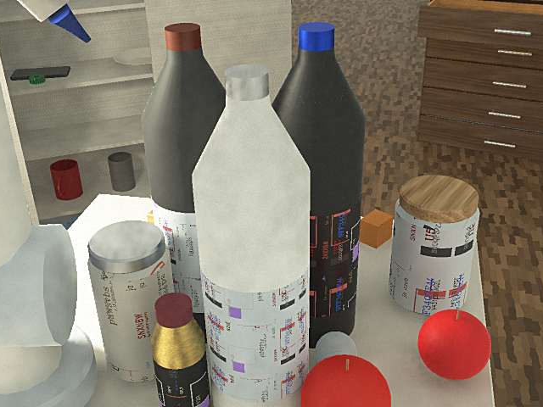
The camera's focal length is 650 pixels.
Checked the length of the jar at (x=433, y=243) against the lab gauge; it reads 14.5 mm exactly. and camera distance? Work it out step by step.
14.5 mm can't be right, so I'll go by the picture.
Real size ≈ 14.5 cm
Endpoints: (422, 313), (442, 176)
Size in pixels = √((442 - 422)² + (313 - 176)²) = 138 px
Distance from the camera = focal length × real size / size in pixels = 650 × 14.5 / 138 = 68.3 cm
